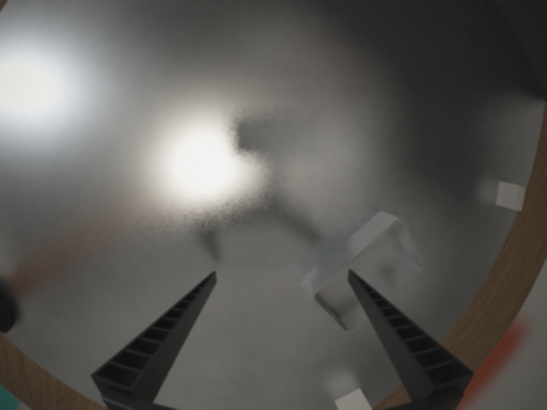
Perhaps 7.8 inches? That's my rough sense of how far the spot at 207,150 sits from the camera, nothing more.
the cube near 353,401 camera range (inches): 9.9
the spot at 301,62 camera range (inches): 6.6
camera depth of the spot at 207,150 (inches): 6.7
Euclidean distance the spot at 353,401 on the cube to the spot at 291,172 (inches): 13.1
